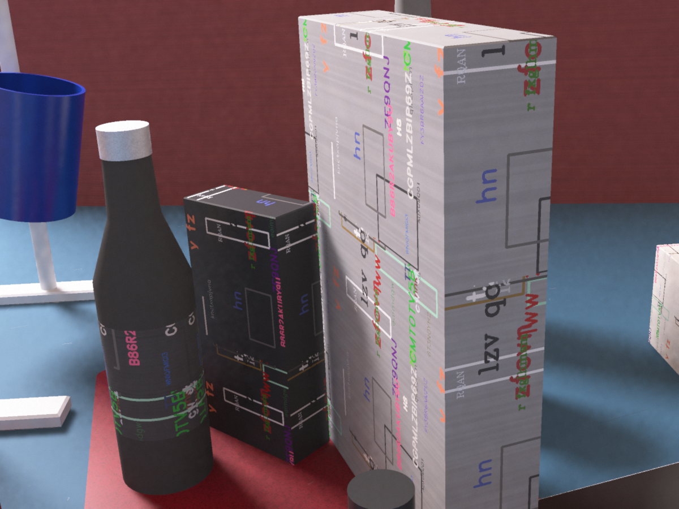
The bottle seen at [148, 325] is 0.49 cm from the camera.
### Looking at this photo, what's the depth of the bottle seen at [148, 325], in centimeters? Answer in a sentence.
0.49 cm can't be right. It looks like about 50.4 cm.

